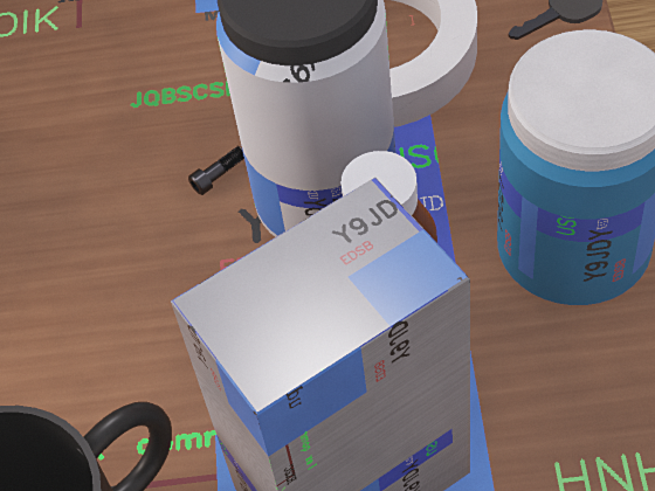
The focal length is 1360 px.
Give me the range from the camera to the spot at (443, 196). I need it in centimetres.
About 69 cm.
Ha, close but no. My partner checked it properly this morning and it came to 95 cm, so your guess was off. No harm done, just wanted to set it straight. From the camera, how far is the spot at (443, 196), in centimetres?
95 cm.
